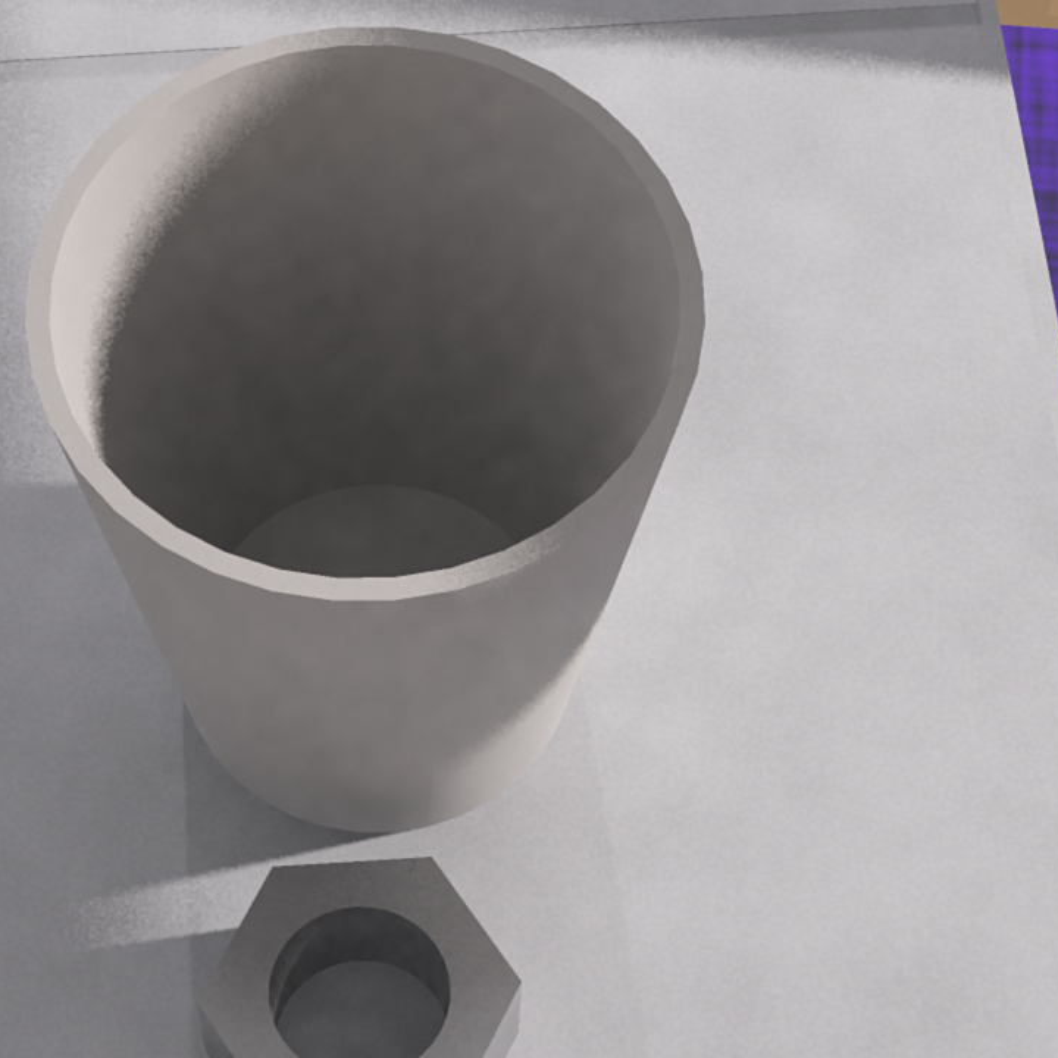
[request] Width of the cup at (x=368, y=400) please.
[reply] 82 mm
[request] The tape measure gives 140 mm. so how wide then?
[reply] 140 mm
